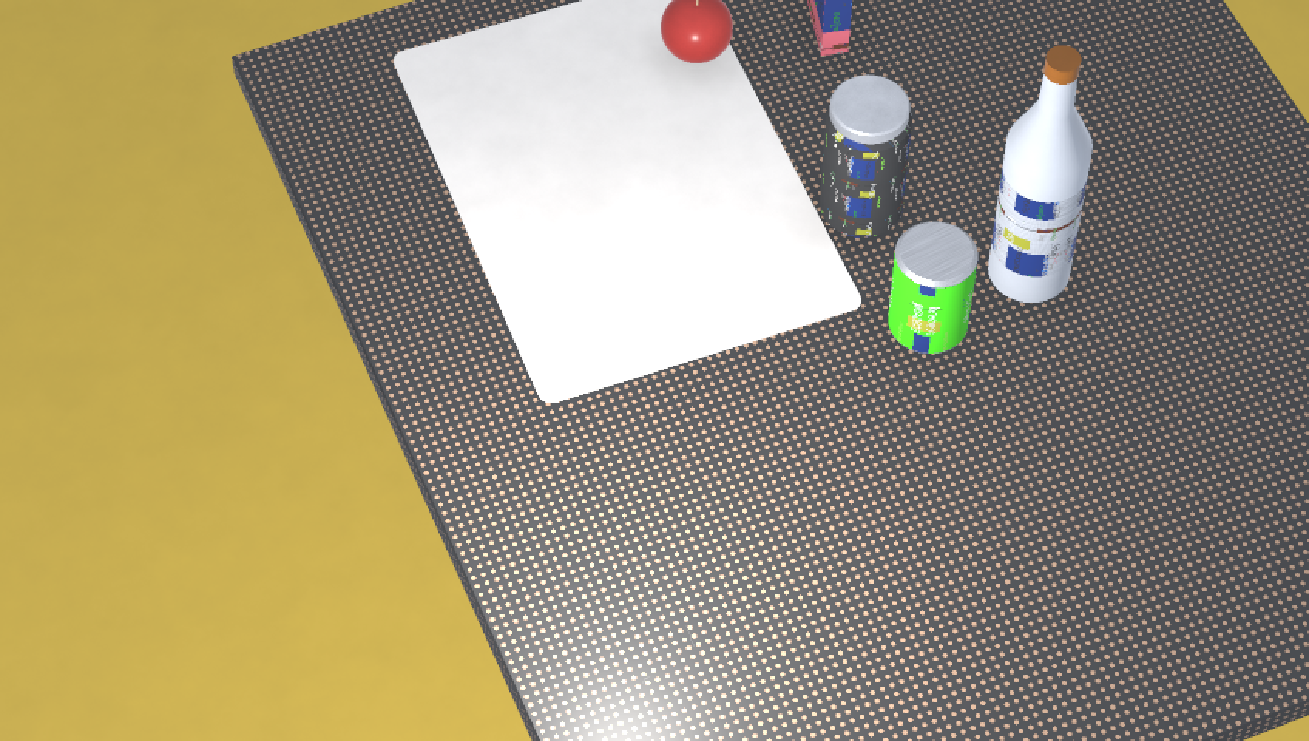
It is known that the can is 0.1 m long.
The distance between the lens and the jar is 2.32 m.
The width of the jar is 0.06 m.
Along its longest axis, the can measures 0.1 m.
